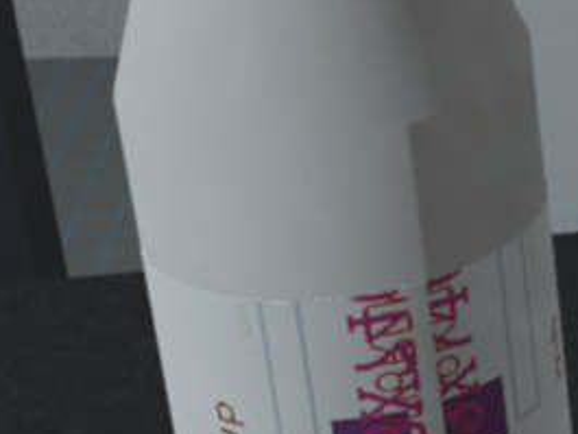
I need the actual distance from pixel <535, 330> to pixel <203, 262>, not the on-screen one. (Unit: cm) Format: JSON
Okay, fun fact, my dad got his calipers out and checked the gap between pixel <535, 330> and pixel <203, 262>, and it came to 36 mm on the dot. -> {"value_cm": 3.6}
